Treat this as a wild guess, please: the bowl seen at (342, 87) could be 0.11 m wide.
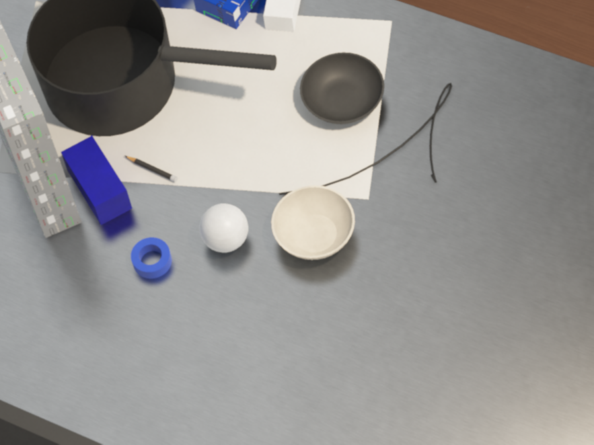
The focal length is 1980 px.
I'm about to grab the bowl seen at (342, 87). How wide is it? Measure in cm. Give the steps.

Distance from the camera ≈ 282.0 cm
Edge pixels: (300, 88), (383, 88)
Size in the image = 383 − 300 = 83 px
True size = distance from the camera × size in the image ÷ focal length = 282.0 × 83 ÷ 1980 = 11.8 cm
